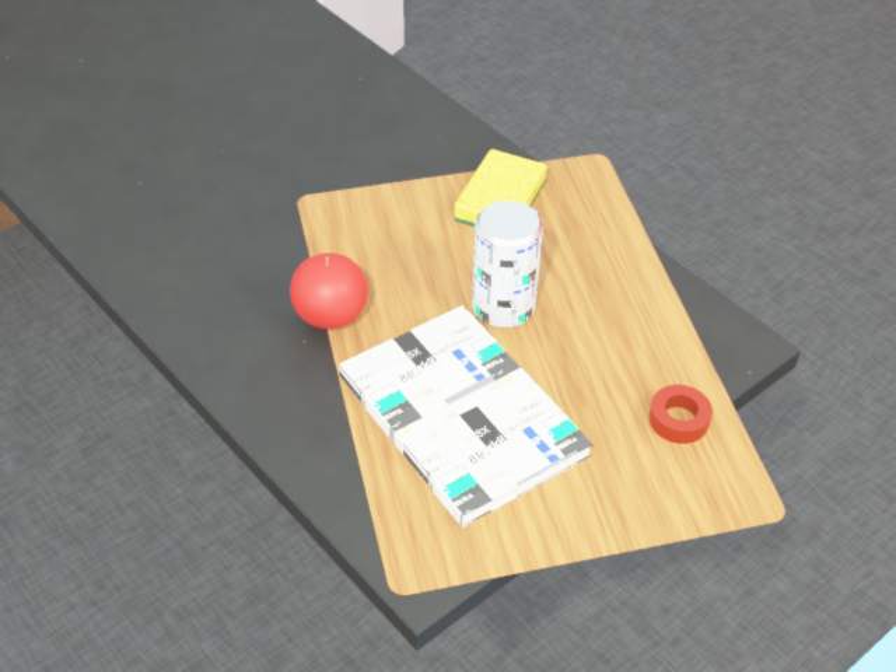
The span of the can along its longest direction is 0.4 feet.
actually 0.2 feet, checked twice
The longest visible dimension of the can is 0.2 feet.
